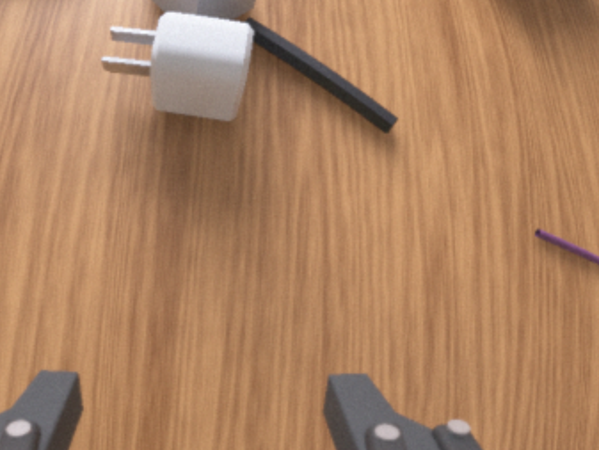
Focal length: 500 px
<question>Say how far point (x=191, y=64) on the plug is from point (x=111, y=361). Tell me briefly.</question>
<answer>10 cm</answer>
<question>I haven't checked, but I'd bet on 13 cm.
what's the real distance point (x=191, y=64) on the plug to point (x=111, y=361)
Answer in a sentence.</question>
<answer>I'd say 10 cm.</answer>
